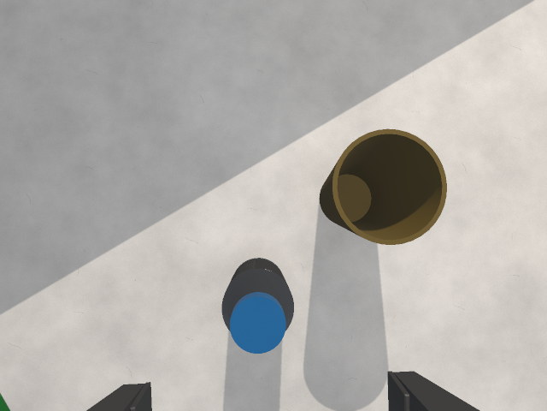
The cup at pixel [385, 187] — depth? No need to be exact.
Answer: It's 31 cm away.
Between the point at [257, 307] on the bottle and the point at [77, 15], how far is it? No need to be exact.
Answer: It comes to 31 cm.
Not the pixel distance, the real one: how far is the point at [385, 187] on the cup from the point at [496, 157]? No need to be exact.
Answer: I'd say 13 cm.
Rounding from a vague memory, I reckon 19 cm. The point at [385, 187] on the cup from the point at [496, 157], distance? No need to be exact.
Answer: It comes to 13 cm.
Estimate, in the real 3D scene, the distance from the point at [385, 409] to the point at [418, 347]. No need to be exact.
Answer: Just about 6 cm.
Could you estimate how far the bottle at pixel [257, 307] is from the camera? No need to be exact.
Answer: I'd estimate 20 cm.
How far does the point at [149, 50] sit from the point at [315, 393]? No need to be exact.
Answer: About 34 cm.
